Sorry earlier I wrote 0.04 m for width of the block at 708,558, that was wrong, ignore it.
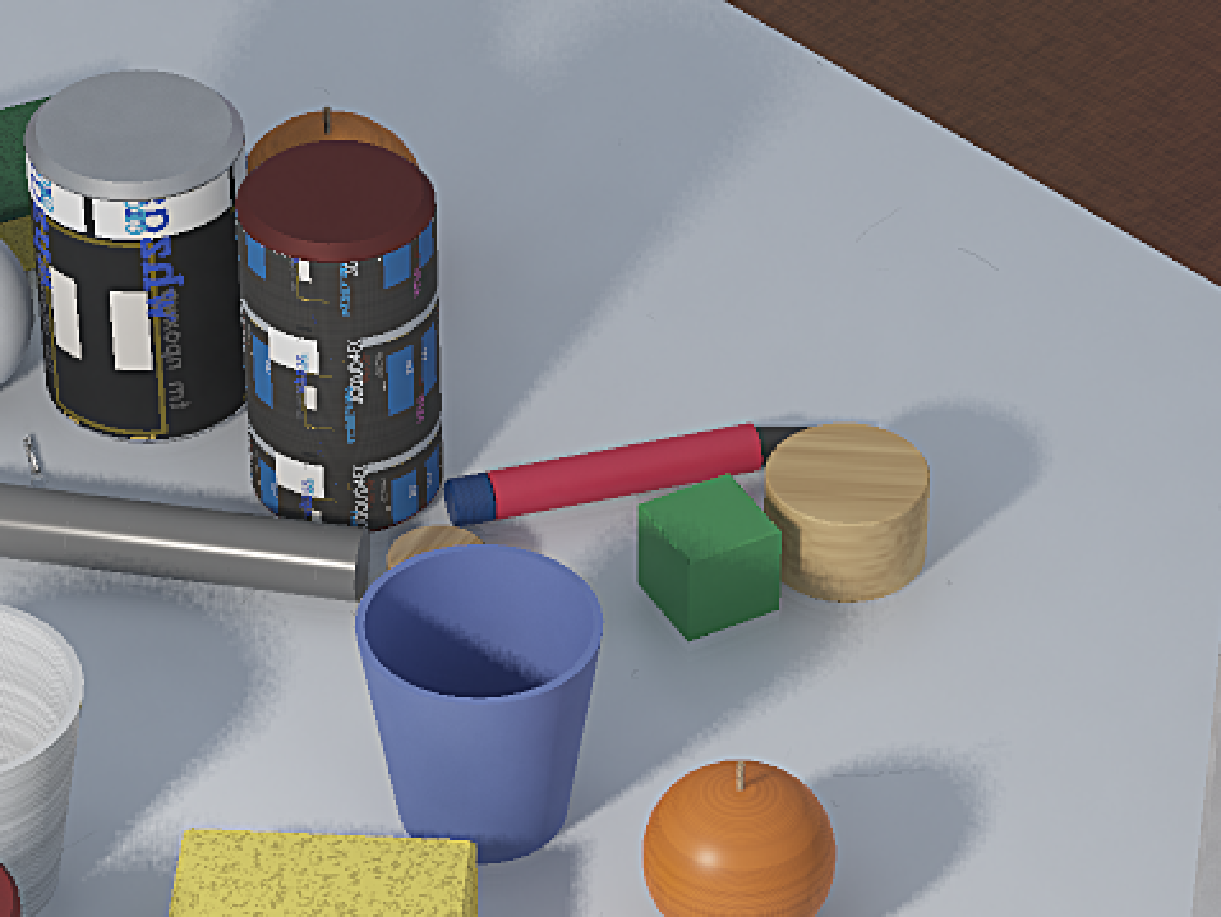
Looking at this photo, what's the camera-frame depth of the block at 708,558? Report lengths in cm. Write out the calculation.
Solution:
Physical span: about 5.2 cm
Edges: (637, 581), (780, 533)
Apparent span = sqrt((780 - 637)^2 + (581 - 533)^2) = 151 px
Focal length: about 5310 px
Distance from the camera = focal length * physical span / apparent span = 5310 * 5.2 / 151 = 182.9 cm
